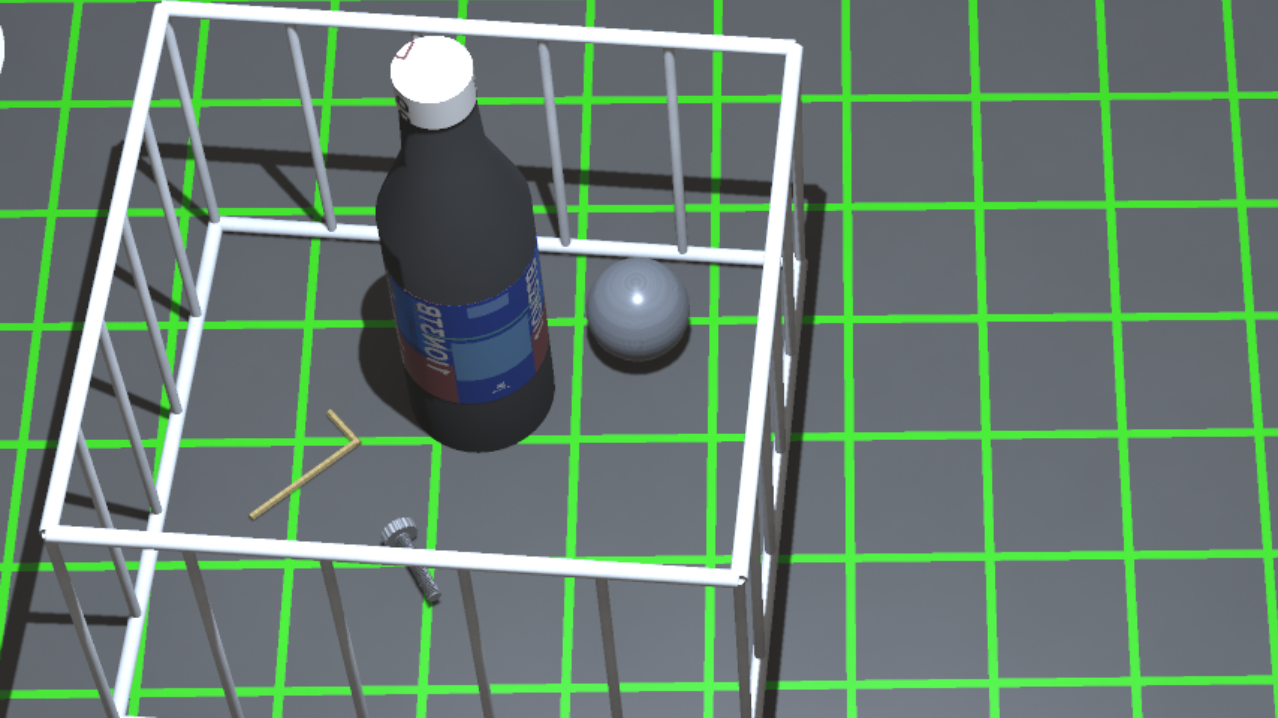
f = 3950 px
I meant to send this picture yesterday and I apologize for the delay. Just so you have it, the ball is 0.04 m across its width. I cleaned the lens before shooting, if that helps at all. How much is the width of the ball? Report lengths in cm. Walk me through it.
True size ≈ 4.0 cm, as given
Answer: 4.0 cm
